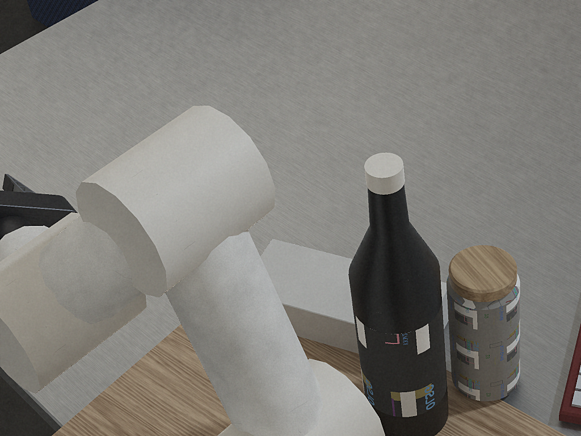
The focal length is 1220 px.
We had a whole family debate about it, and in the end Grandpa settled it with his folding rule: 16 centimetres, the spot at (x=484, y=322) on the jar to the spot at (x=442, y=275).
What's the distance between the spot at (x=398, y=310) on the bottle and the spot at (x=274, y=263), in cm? 21 centimetres
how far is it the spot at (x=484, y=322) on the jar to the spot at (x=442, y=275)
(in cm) 16 centimetres
